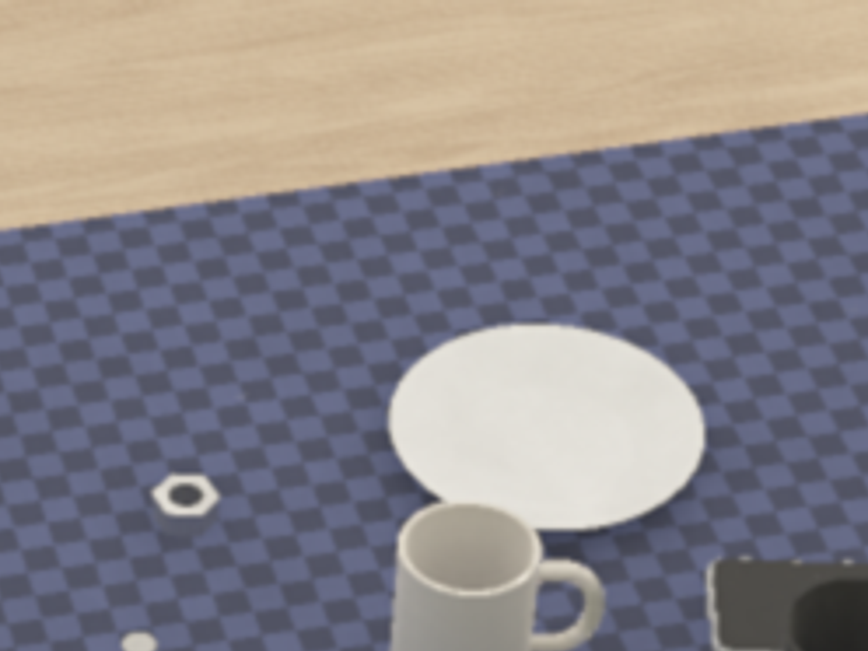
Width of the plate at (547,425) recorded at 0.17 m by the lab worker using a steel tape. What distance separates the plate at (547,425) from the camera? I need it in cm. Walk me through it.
True span = 17.0 cm (as stated)
Edge pixels: (393, 427), (701, 427)
Apparent span = 701 - 393 = 308 px
Focal length ≈ 4530 px
Depth = focal length × true span / apparent span = 4530 × 17.0 / 308 = 250.0 cm
